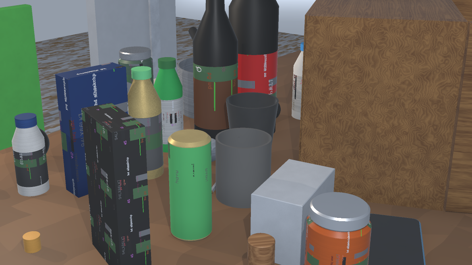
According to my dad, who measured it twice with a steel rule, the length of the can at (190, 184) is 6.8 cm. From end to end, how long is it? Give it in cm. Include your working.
True size ≈ 6.8 cm (given)
There's nothing to calculate: the length is 6.8 cm.
